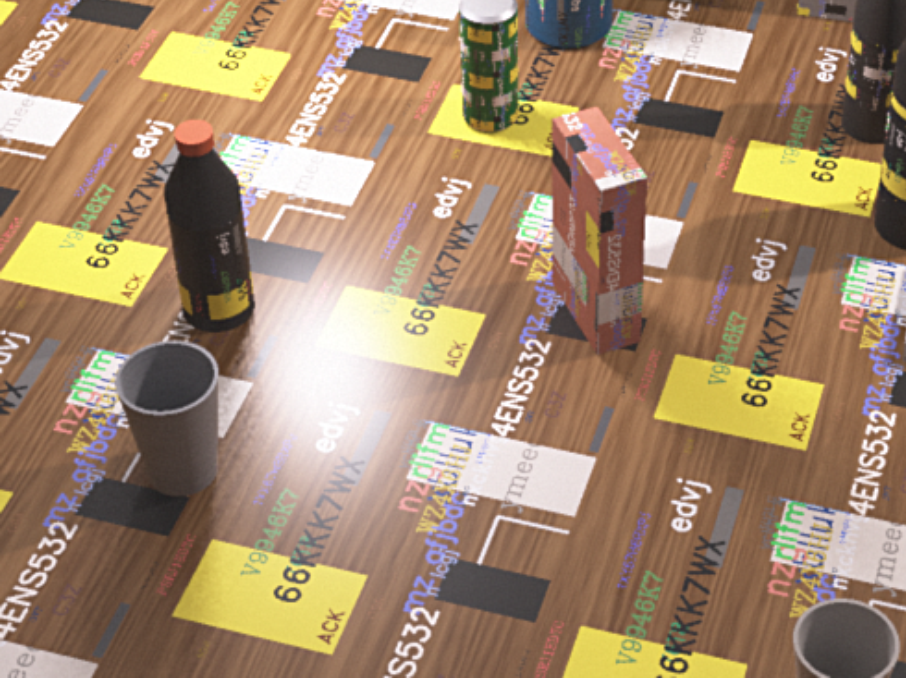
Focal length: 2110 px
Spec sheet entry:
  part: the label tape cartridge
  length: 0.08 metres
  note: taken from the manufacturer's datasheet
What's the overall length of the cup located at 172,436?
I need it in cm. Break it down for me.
Depth ≈ 163.3 cm
Edges: (166, 342), (166, 494)
Size in pixels = 494 − 342 = 152 px
True size = depth × size in pixels ÷ focal length = 163.3 × 152 ÷ 2110 = 11.8 cm
